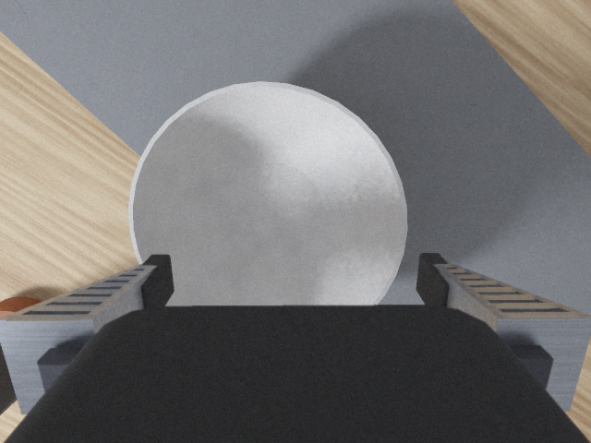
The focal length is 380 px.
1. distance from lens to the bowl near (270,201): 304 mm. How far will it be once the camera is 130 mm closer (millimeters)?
174 mm
